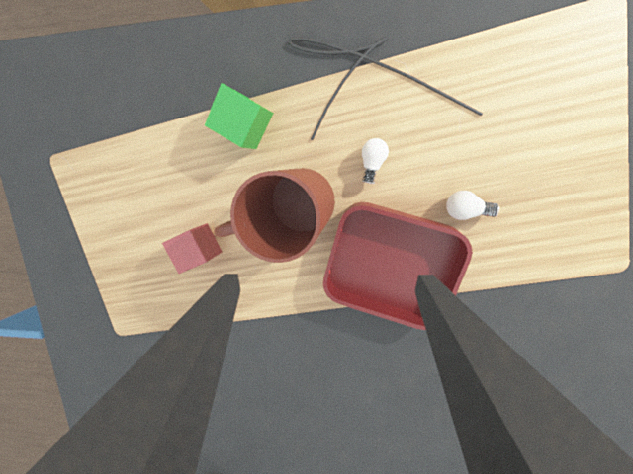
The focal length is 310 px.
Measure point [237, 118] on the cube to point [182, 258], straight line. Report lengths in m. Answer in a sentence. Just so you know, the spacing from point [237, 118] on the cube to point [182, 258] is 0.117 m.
As the crow flies, point [237, 118] on the cube to point [182, 258] is 0.117 m.
